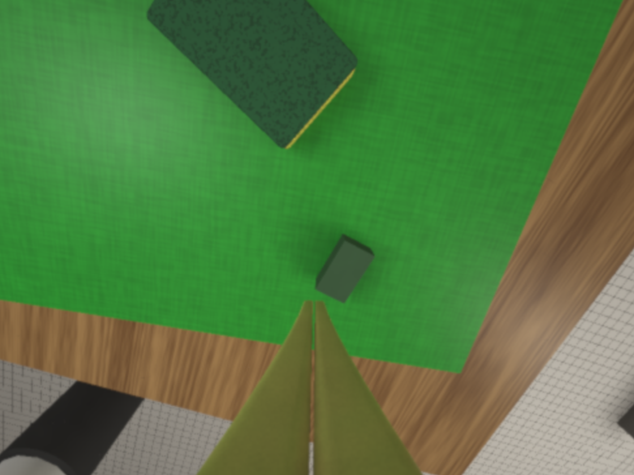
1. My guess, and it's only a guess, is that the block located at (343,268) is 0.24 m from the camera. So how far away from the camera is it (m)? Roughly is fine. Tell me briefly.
Its depth is about 0.21 m.
